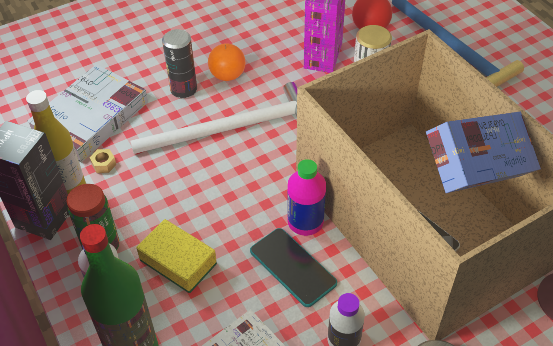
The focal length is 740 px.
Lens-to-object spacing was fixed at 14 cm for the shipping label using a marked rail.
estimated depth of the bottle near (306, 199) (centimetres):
116
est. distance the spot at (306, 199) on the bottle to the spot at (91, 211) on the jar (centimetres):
33
